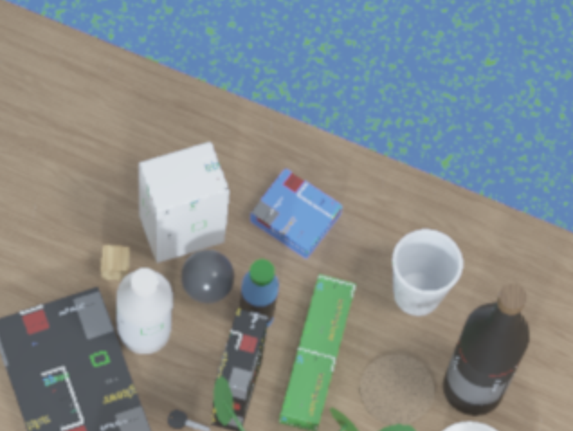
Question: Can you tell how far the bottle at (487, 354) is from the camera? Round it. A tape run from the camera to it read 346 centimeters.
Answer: 346 centimeters from the camera.

